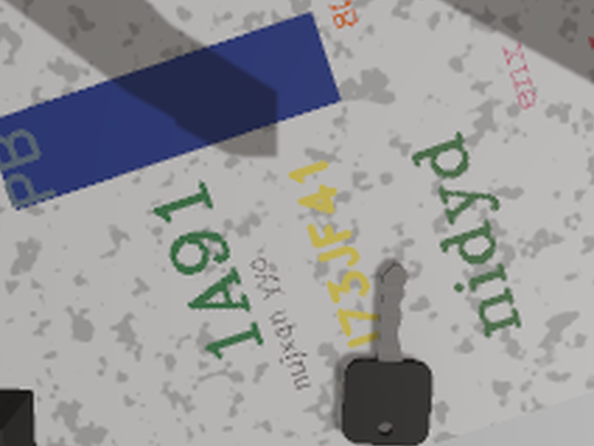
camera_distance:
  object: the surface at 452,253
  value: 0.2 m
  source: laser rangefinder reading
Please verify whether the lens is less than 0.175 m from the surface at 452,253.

No

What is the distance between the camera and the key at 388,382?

Approximately 0.205 m

